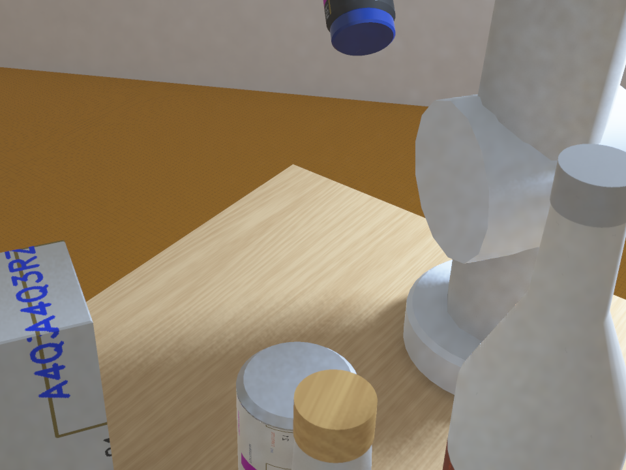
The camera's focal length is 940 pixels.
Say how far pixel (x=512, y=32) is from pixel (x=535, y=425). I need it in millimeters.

251 millimeters

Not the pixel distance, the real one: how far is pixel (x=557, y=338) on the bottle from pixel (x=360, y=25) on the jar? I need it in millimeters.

504 millimeters

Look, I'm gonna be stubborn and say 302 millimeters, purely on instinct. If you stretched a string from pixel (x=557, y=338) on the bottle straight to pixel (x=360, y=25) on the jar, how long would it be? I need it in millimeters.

504 millimeters

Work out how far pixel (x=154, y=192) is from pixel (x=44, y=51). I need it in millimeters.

750 millimeters

